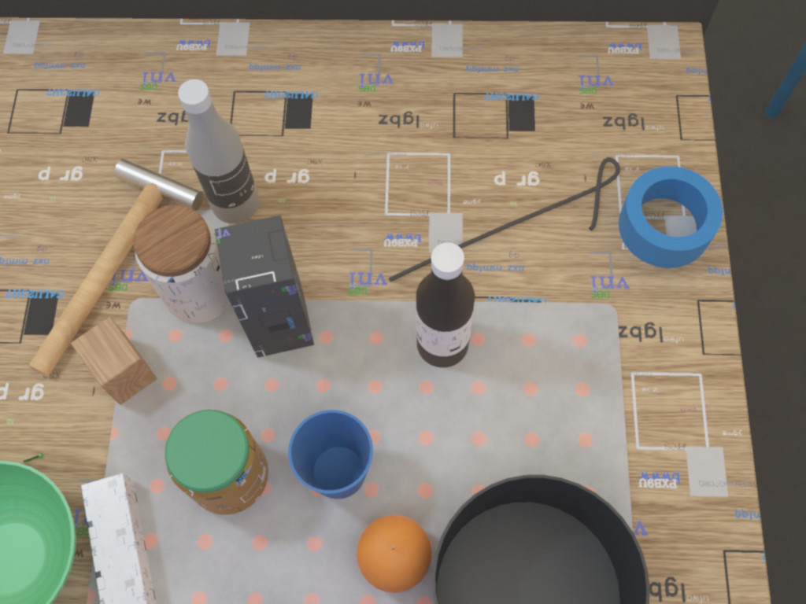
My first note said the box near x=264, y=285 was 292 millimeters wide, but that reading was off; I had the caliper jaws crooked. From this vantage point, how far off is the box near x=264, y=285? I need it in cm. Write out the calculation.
True size ≈ 7.2 cm
Endpoints: (226, 295), (299, 279)
Size in pixels = √((299 − 226)² + (295 − 279)²) = 75 px
Focal length ≈ 940 px
Depth = focal length × true size ÷ size in pixels = 940 × 7.2 ÷ 75 = 90.2 cm
